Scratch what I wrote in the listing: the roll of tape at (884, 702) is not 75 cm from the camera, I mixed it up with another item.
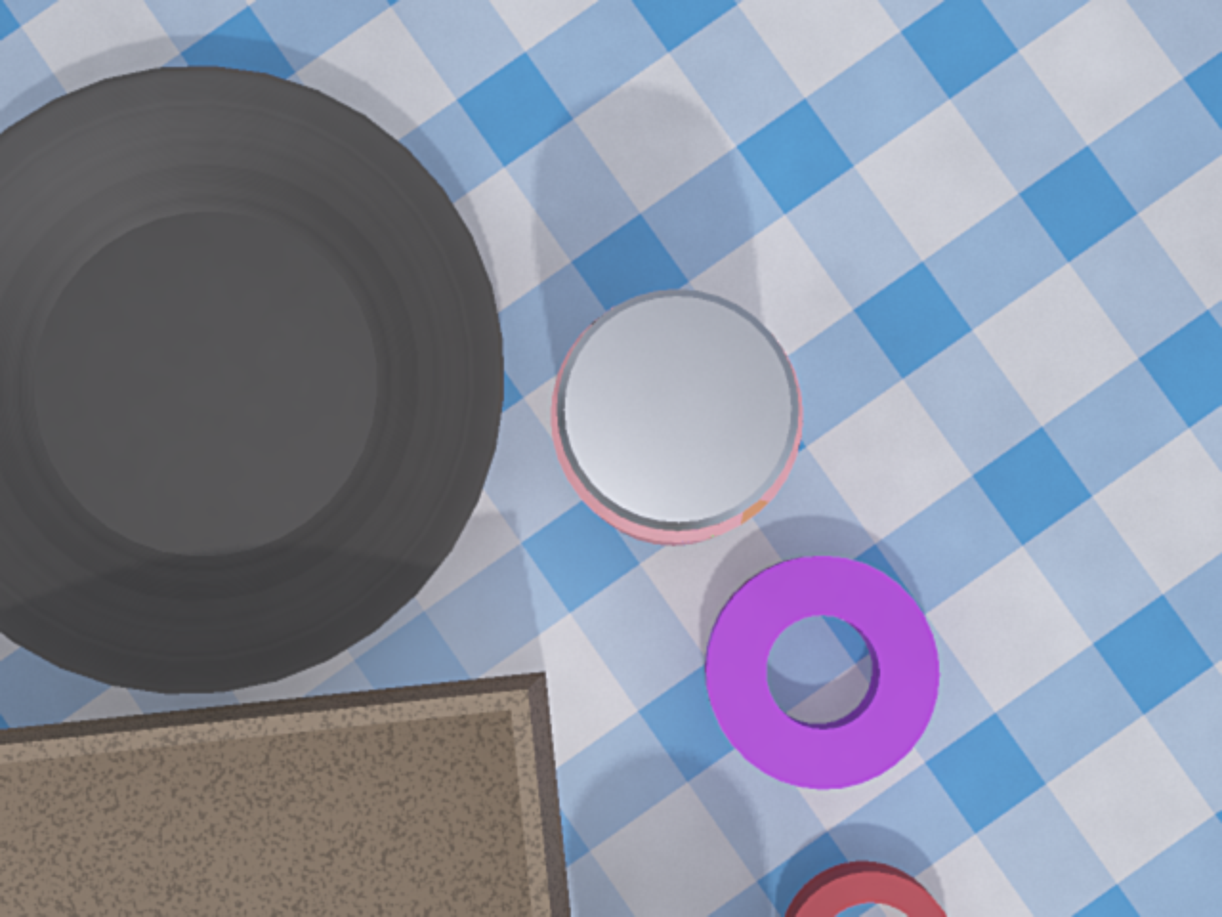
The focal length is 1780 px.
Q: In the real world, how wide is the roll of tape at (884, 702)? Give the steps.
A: Depth ~ 50.1 cm
Edge pixels: (705, 673), (938, 673)
Apparent span = 938 - 705 = 233 px
Physical span = depth * apparent span / focal length = 50.1 * 233 / 1780 = 6.6 cm
